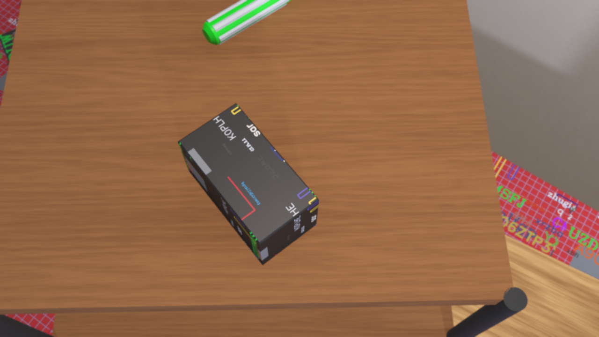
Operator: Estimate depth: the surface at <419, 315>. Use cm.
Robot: 48.9
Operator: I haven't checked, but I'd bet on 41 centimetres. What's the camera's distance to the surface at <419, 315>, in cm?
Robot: 48.9
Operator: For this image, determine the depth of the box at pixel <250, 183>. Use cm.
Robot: 33.3
